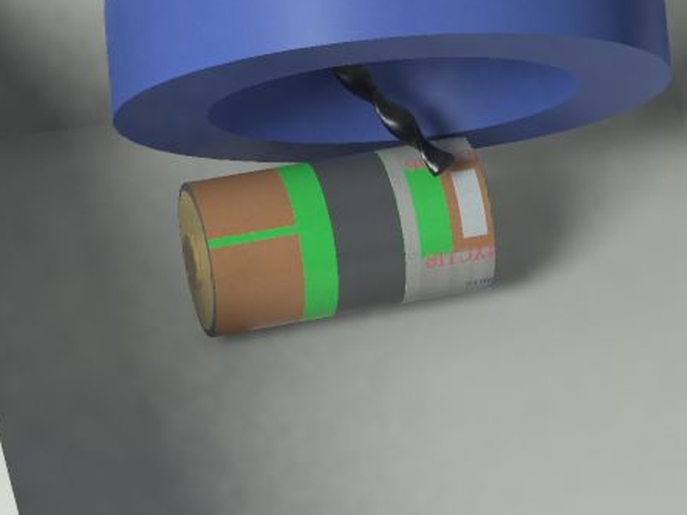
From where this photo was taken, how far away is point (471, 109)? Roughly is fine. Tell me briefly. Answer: Measured from the camera, point (471, 109) is 33 inches away.
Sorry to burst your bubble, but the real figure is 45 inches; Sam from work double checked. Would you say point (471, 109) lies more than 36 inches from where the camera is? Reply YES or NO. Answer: YES
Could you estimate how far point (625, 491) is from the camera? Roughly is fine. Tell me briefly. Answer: The distance from the camera to point (625, 491) is 43 inches.
